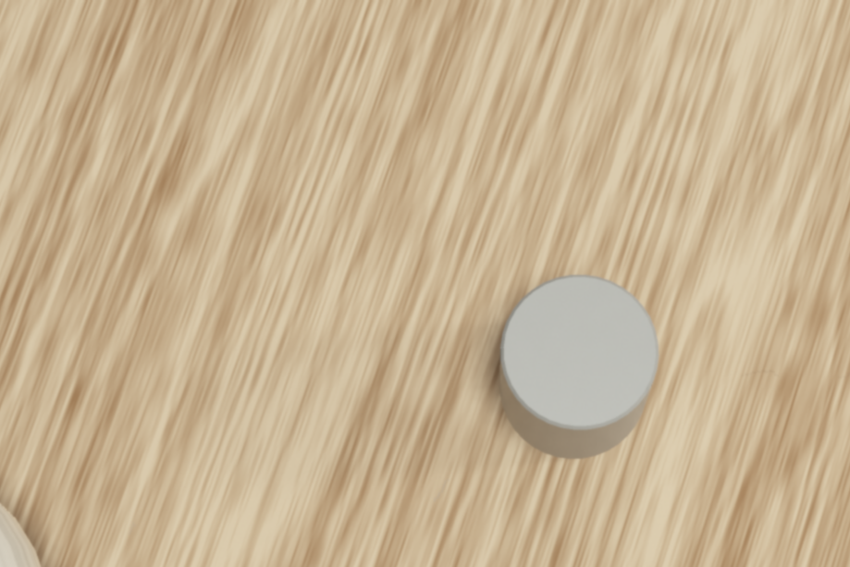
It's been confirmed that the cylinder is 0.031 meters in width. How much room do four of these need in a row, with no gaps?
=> Going by the figure you gave, it's 0.124 meters.
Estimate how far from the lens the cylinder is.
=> It's 0.503 meters away.
